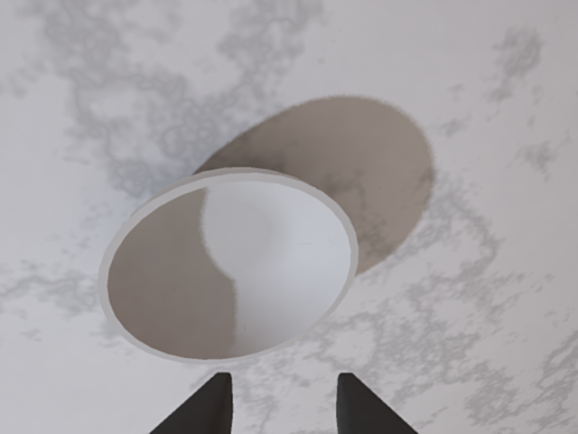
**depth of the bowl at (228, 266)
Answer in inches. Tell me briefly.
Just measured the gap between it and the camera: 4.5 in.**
The distance between the lens and the bowl at (228, 266) is 4.5 in.

